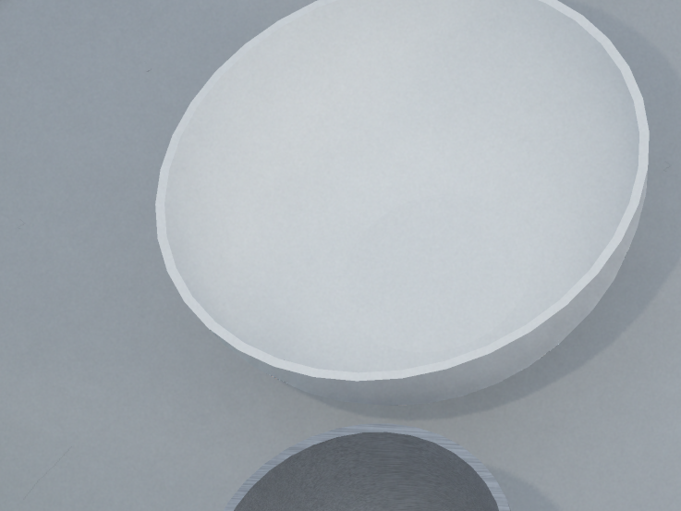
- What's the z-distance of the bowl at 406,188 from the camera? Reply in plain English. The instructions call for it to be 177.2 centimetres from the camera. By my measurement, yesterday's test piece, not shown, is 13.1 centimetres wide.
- The distance from the camera to the bowl at 406,188 is 109.7 centimetres.
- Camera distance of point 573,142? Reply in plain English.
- The scene depth at point 573,142 is 107.1 centimetres.
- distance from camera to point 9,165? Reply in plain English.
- In camera coordinates, point 9,165 has a depth of 115.1 centimetres.
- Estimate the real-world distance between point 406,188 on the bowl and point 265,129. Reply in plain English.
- Measured in 3D, the distance from point 406,188 on the bowl to point 265,129 is 5.1 centimetres.
